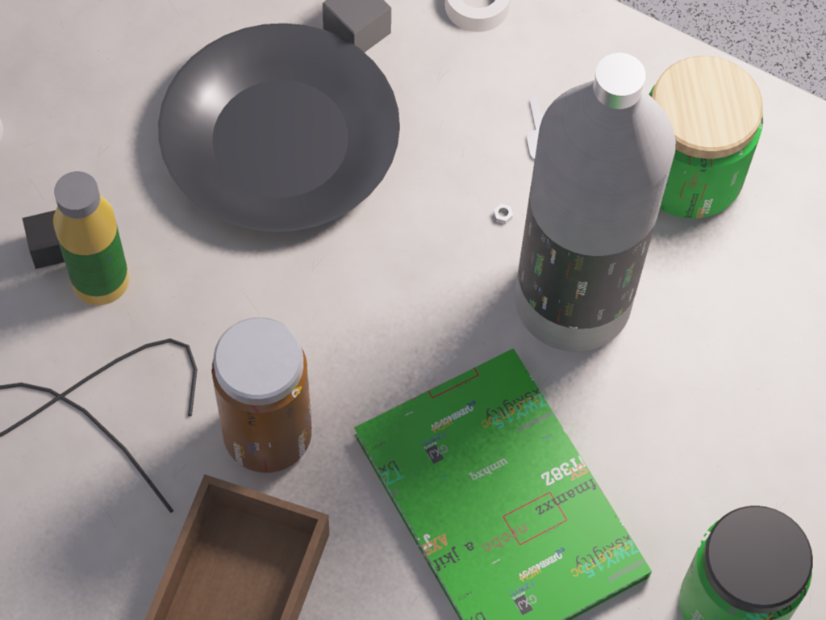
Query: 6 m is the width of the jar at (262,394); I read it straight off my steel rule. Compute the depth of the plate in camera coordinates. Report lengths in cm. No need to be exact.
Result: 154 centimetres
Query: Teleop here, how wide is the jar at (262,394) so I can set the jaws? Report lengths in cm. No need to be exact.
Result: I think there's been a mix-up: it looks like 6 centimetres, not 6 m.
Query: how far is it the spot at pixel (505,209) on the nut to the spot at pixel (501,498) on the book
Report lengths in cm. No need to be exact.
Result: 24 centimetres
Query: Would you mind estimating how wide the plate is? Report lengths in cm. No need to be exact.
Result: 18 centimetres
